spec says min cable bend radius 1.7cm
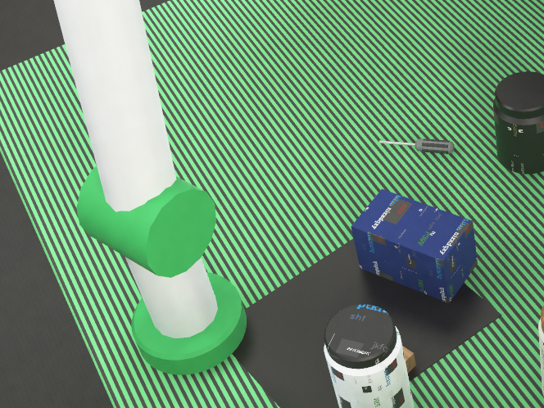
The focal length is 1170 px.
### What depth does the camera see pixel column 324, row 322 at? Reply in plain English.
Seen from the camera, pixel column 324, row 322 lies at a depth of 130.4cm.

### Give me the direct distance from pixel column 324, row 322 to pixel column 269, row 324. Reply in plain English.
The distance from pixel column 324, row 322 to pixel column 269, row 324 is 6.2cm.

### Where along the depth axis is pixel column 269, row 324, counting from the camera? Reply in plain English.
Pixel column 269, row 324 is at a depth of 131.8cm.

